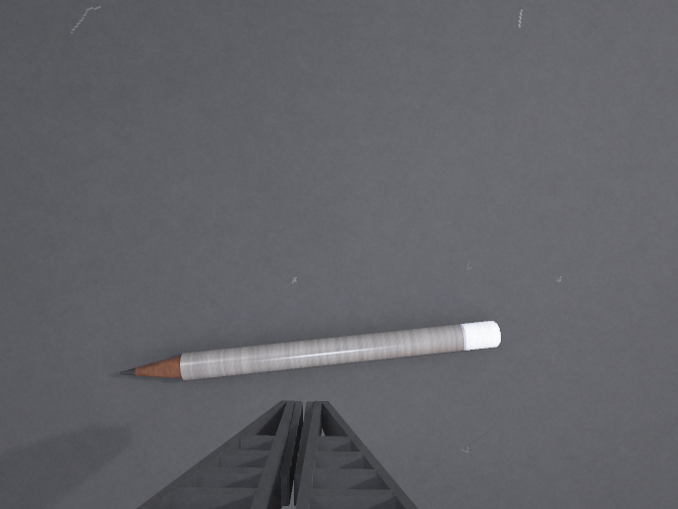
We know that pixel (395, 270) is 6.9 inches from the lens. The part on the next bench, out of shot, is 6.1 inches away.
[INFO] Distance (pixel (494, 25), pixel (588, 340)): 4.4 inches
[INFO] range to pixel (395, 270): 6.9 inches
